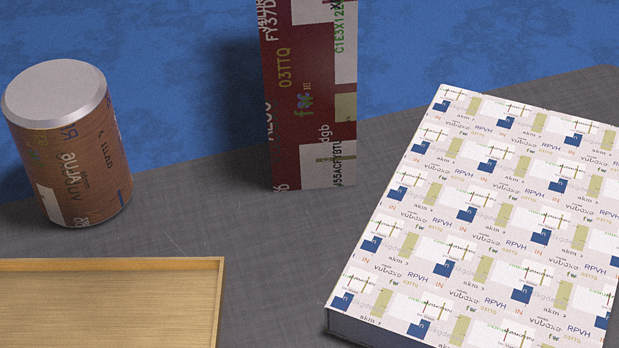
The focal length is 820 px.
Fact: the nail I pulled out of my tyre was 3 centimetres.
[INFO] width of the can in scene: 7 centimetres
